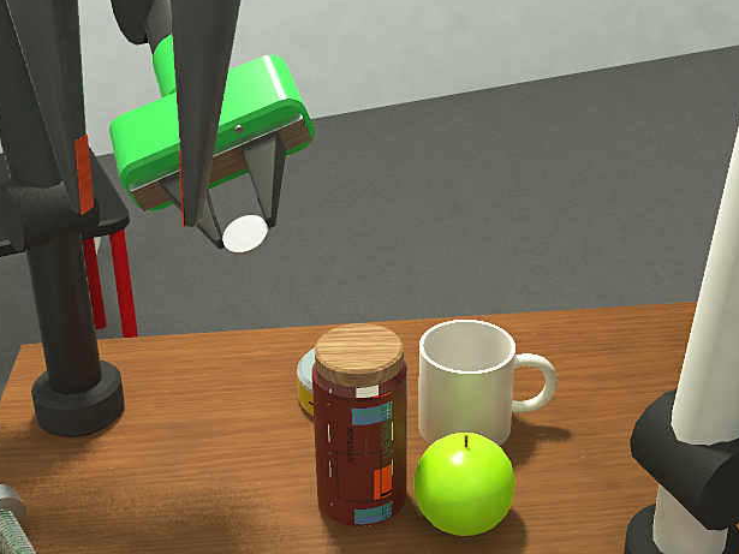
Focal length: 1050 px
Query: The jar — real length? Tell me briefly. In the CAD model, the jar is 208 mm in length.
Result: The longest visible dimension of the jar is 208 mm.
